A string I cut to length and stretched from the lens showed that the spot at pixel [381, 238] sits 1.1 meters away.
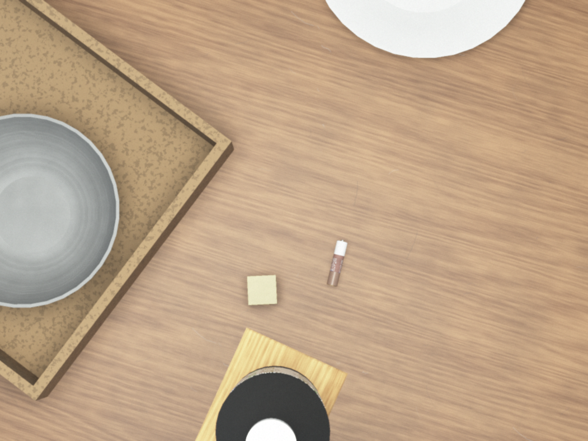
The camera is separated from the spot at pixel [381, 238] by 1.1 meters.
